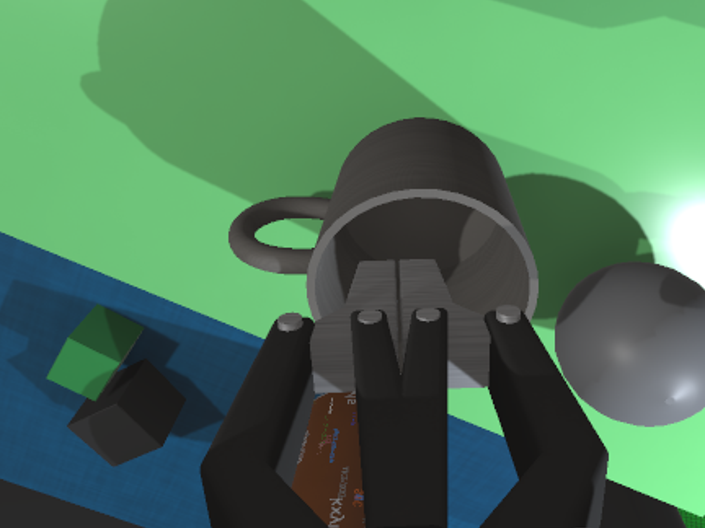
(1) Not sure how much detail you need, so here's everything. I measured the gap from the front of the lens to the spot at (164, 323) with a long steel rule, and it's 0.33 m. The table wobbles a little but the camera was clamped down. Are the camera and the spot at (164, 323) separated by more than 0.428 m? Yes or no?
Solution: No
